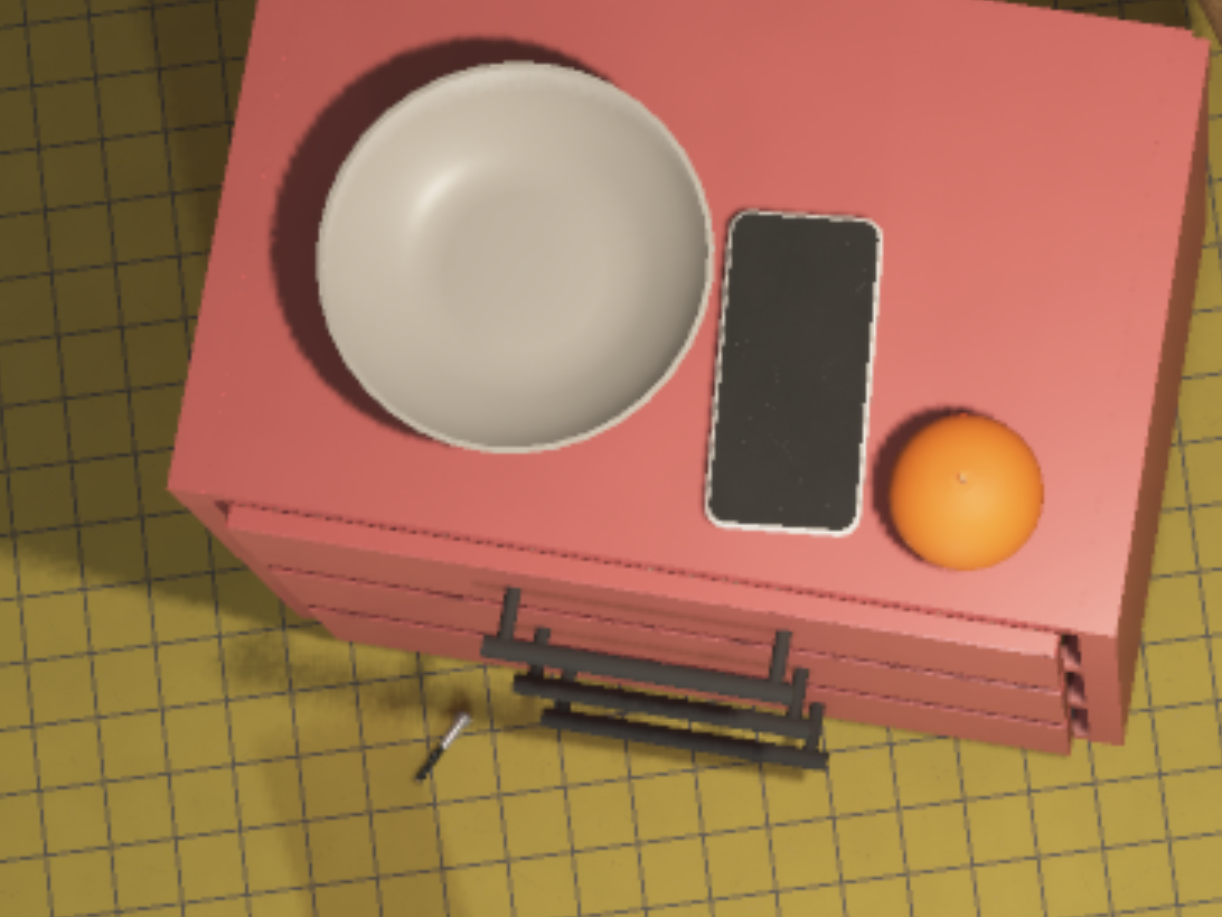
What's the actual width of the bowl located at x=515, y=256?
Around 19 cm.
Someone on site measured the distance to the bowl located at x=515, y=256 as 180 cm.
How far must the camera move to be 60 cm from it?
120 cm.
